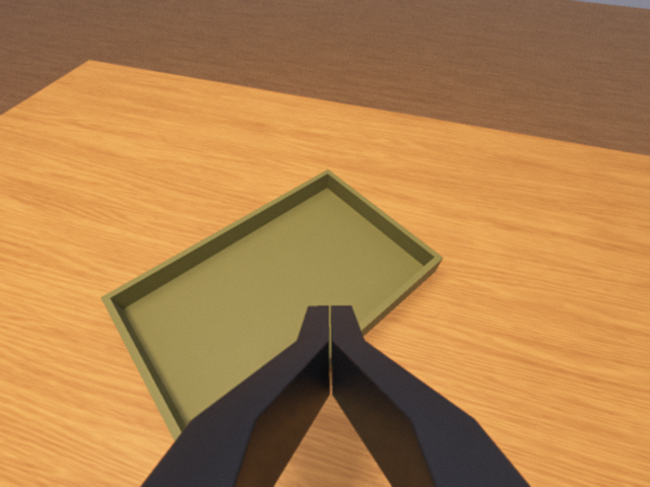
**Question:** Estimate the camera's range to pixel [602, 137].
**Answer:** 1.916 m.

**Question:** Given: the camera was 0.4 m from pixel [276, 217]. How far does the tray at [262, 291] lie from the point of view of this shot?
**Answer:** 0.338 m.

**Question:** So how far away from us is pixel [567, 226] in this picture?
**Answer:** 0.407 m.

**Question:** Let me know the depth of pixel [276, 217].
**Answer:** 0.4 m.

